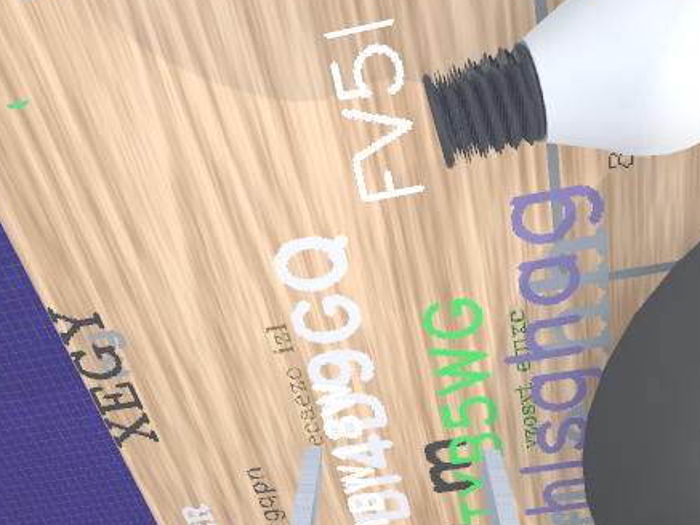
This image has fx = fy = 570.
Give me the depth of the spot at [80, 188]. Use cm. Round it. 19 centimetres
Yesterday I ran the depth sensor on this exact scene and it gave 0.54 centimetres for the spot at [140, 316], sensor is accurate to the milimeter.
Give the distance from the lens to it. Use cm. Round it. About 21 centimetres, going by the photo. Is 0.54 centimetres a typo?
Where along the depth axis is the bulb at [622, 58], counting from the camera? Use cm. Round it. 12 centimetres
